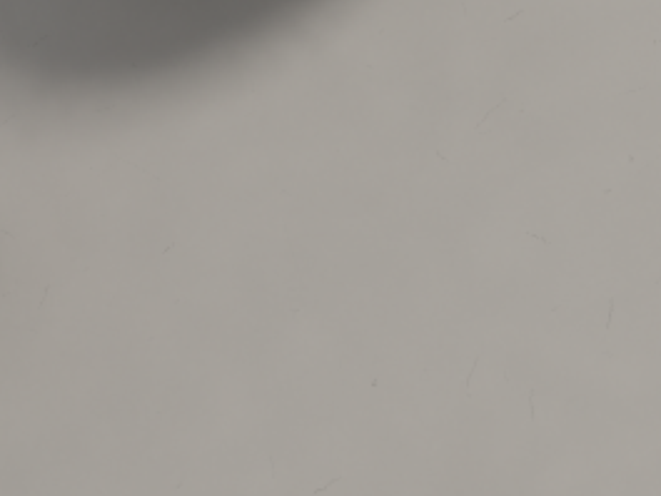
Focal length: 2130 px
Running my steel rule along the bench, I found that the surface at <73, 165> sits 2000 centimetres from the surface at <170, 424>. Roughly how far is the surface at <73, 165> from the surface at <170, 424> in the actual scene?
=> About 11.4 centimetres, going by the photo. Is 2000 centimetres a typo?
